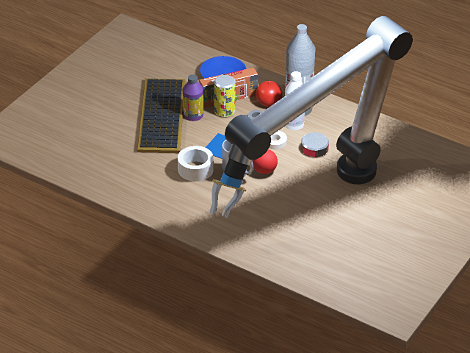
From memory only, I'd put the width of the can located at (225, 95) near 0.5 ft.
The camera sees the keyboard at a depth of 15.9 ft.
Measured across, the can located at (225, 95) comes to 0.2 ft.
